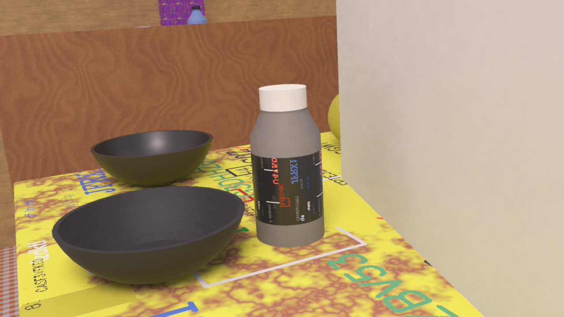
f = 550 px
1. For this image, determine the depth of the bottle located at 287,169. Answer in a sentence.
Relative to the camera, the bottle located at 287,169 sits at a depth of 340 mm.
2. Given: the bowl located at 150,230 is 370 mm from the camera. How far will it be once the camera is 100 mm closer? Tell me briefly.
That comes to 270 mm.
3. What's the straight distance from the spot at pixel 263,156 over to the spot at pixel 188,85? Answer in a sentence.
The 3D distance between the spot at pixel 263,156 and the spot at pixel 188,85 comes to 518 mm.
